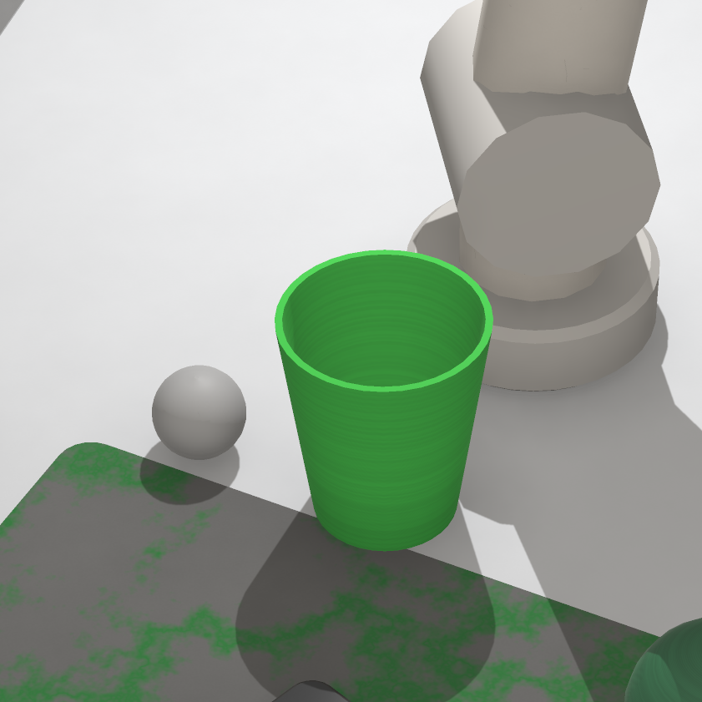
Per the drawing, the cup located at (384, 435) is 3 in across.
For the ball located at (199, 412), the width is 1.5 in.
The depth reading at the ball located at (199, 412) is 46.4 in.
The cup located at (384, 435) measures 3 in across.
